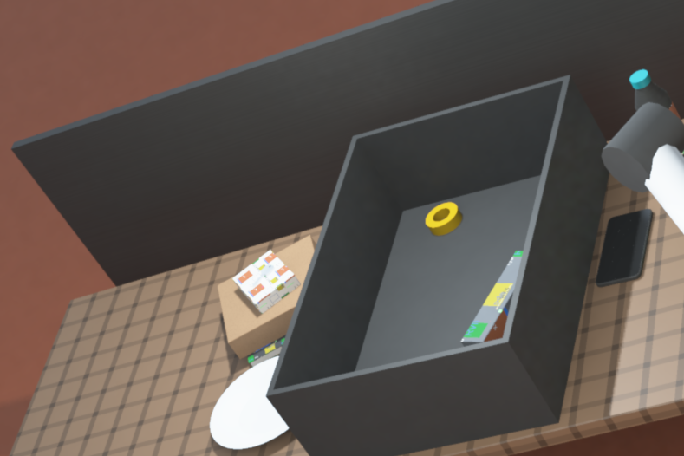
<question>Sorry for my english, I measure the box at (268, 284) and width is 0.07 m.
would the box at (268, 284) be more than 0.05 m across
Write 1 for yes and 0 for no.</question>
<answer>1</answer>
